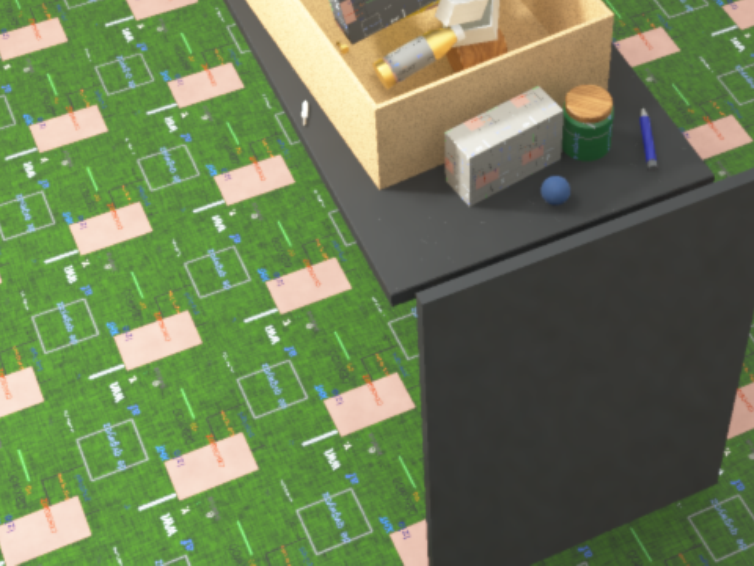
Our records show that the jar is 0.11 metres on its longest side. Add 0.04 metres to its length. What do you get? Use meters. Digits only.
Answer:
0.15
